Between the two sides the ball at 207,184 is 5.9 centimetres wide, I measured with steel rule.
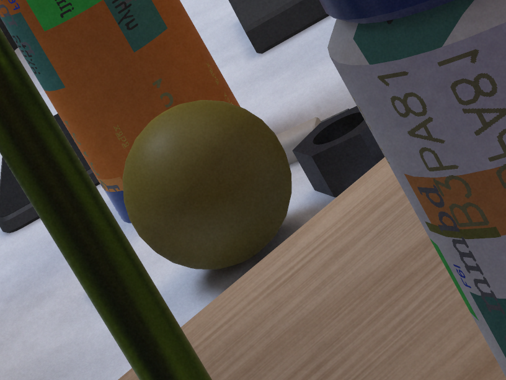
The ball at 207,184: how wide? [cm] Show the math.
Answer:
Real span = 5.9 cm, as given
So the width is 5.9 cm.
